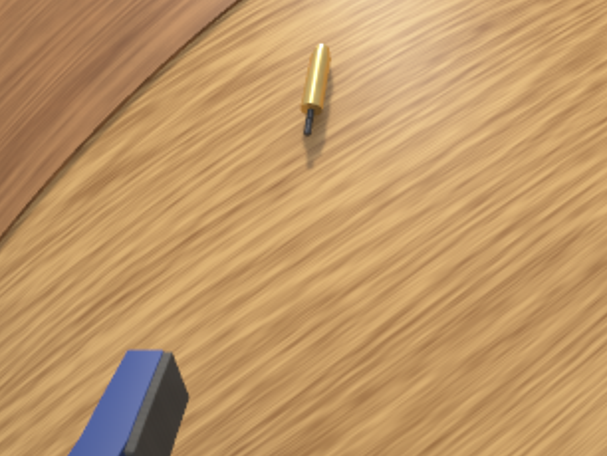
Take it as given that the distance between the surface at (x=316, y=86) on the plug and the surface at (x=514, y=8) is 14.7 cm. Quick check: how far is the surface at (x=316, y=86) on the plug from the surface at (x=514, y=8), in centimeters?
14.7
